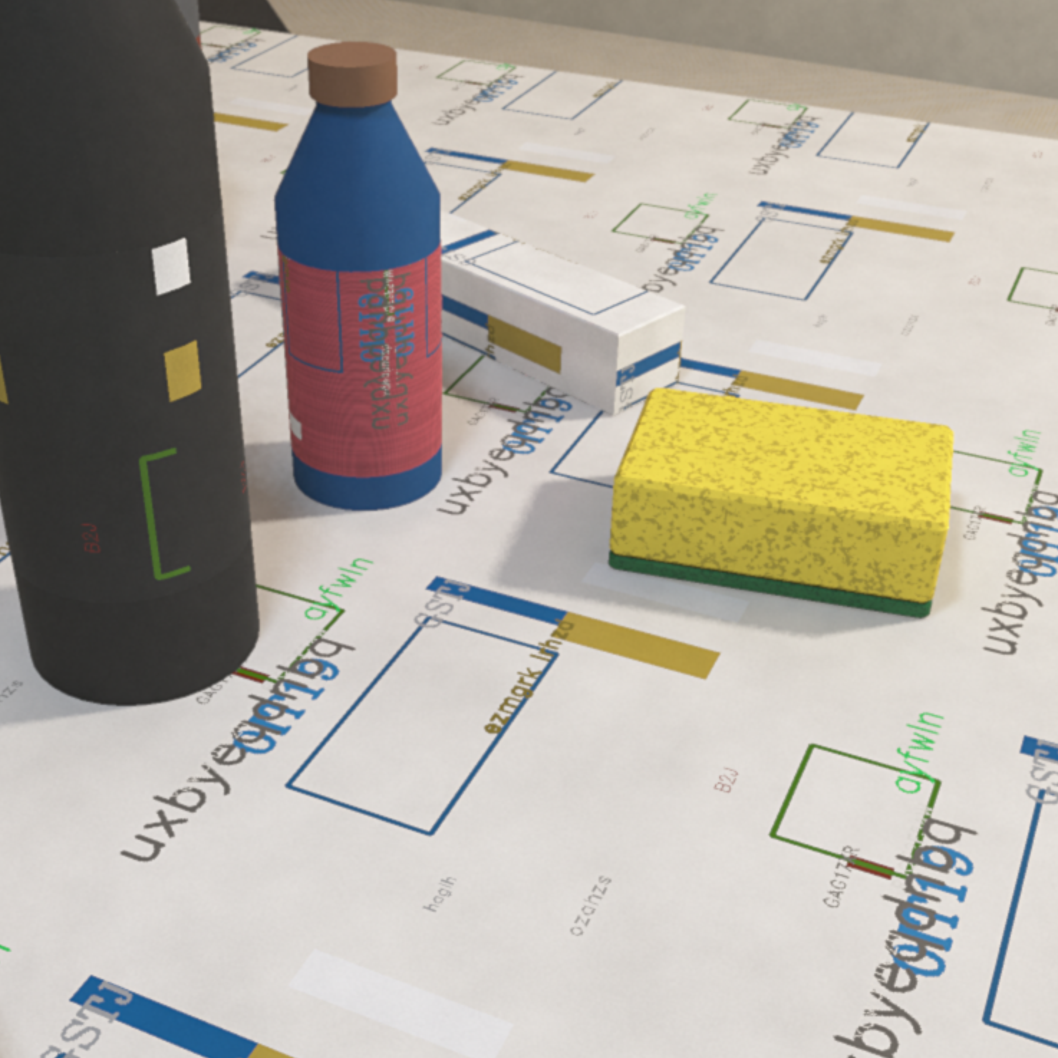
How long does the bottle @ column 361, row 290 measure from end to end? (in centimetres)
16.6 centimeters

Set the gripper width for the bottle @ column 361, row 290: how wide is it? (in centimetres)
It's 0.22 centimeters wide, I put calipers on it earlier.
Roughly 5.6 centimeters. The 0.22 centimeters figure must have the wrong number or unit.

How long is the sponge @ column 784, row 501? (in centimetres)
11.1 centimeters

